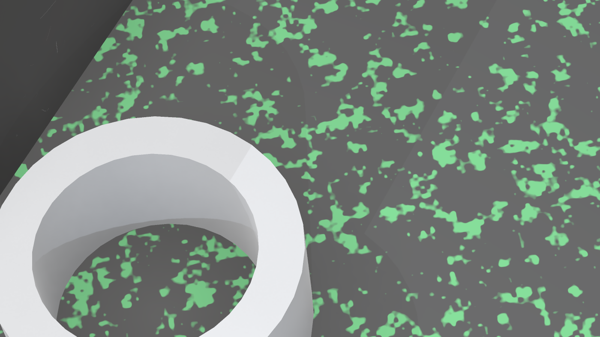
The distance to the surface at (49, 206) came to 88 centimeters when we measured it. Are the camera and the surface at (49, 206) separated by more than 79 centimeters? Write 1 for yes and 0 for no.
1

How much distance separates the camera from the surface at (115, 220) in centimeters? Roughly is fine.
93 centimeters.

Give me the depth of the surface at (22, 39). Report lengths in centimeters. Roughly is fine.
The camera is 92 centimeters from the surface at (22, 39).

